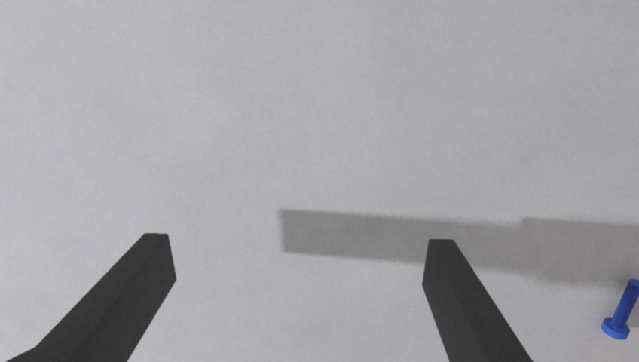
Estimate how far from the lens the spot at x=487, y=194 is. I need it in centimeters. 14.2
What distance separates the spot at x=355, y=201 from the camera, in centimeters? 14.6
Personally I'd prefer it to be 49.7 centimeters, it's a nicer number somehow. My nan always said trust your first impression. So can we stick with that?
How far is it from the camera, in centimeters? 14.6
